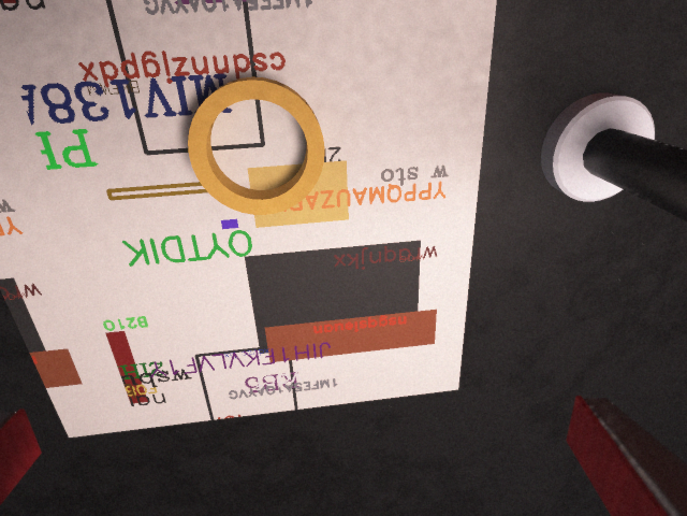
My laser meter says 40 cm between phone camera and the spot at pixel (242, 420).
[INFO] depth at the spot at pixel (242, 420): 40 cm
